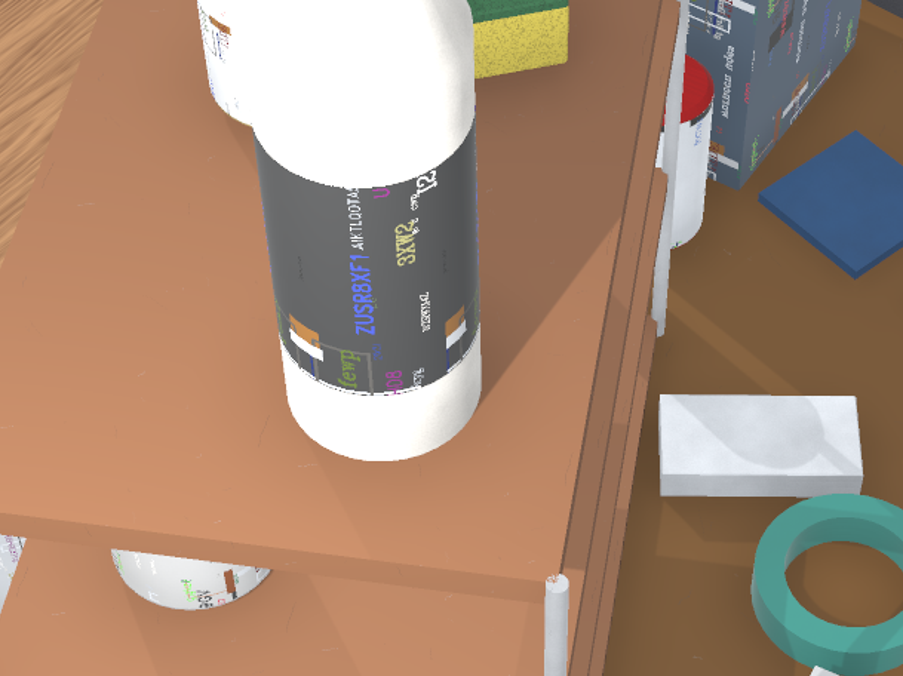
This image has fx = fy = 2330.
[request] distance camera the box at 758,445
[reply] 4.5 feet
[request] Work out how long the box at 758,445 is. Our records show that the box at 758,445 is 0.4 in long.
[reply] Roughly 0.4 feet. The 0.4 in figure must have the wrong number or unit.
